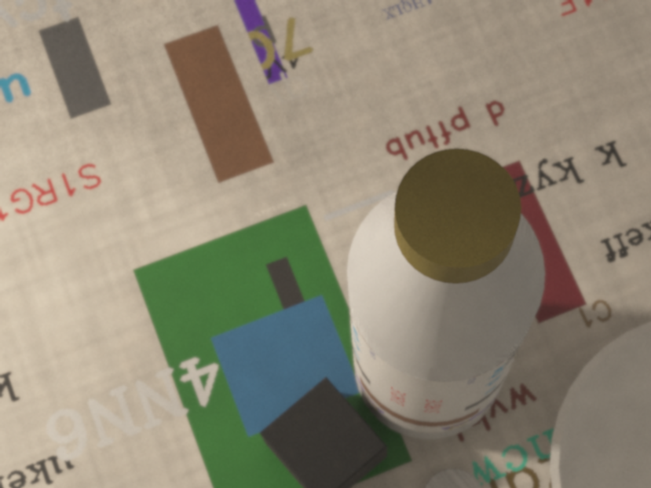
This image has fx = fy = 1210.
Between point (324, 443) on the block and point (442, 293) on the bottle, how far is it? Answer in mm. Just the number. 128
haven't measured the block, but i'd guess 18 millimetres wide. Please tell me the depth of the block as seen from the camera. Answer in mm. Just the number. 415
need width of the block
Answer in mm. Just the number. 31
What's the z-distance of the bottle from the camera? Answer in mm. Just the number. 304
